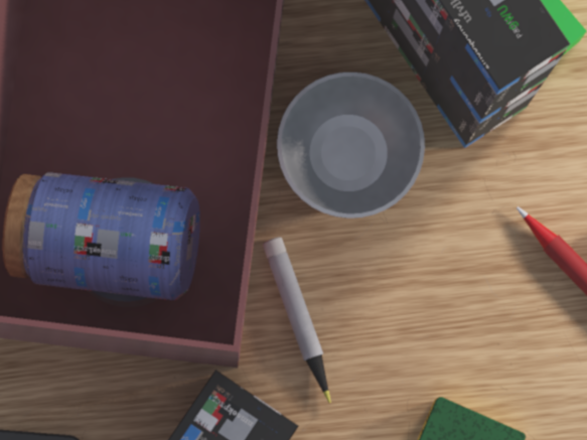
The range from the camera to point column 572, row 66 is 6.5 feet.
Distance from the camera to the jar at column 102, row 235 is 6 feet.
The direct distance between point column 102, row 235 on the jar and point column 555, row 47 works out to 1.1 feet.
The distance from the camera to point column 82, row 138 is 6.5 feet.
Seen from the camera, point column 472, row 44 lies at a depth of 5.7 feet.
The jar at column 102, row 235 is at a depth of 6 feet.
